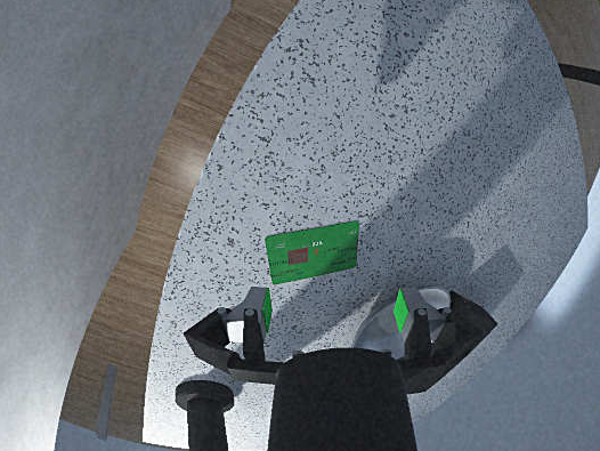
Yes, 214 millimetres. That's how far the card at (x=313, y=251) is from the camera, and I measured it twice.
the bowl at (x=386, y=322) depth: 288 millimetres
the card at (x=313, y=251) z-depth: 214 millimetres
